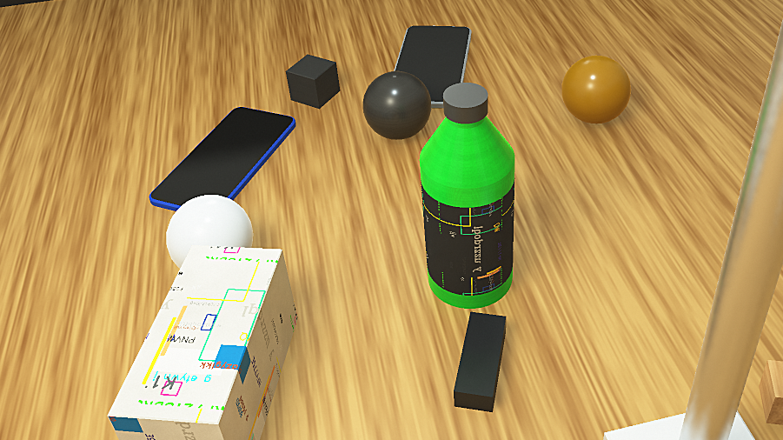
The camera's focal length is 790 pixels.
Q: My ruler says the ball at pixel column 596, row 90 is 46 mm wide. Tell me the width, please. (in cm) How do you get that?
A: Real span ≈ 4.6 cm (your figure)
There's nothing to calculate: the width is 4.6 cm.
